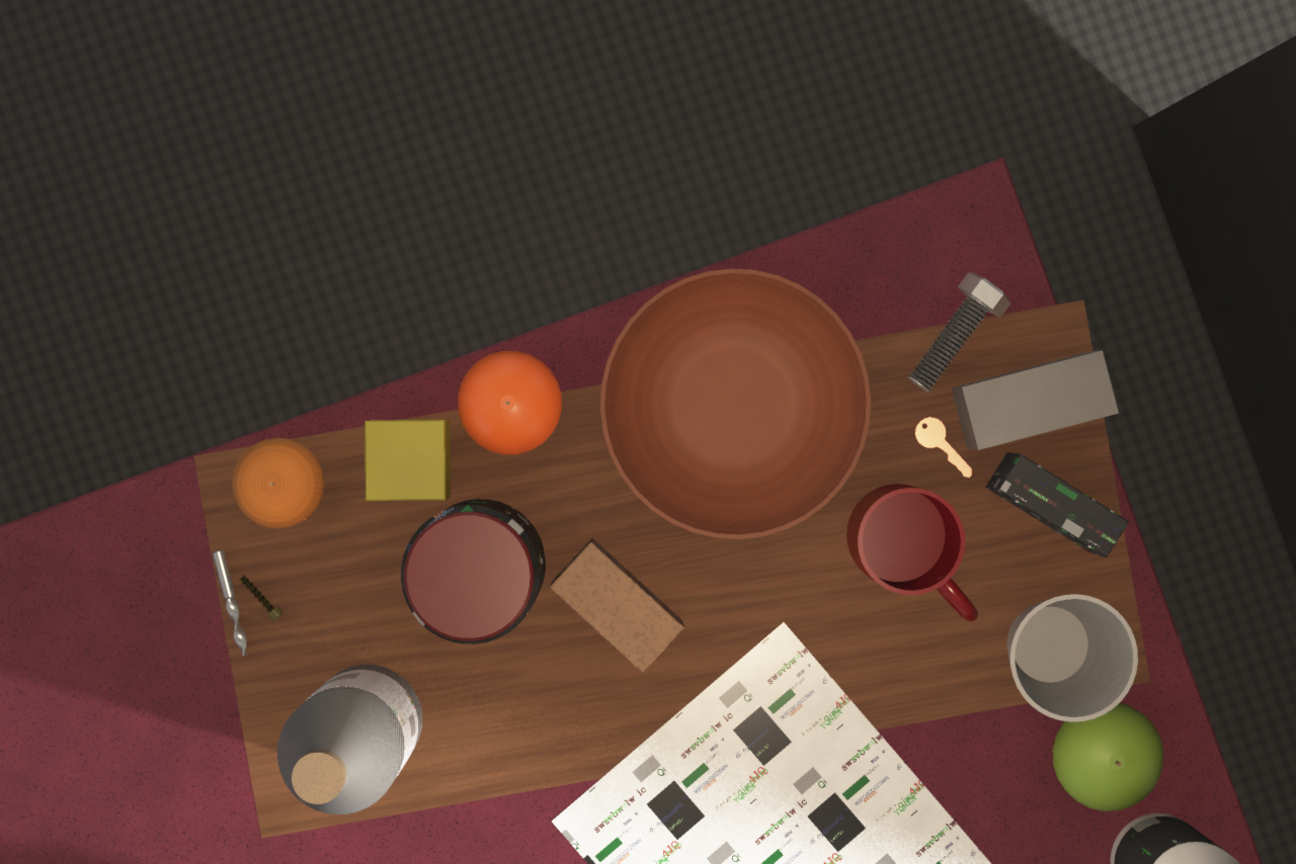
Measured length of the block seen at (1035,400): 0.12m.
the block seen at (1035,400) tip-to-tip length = 0.12m
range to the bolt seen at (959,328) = 2.2m
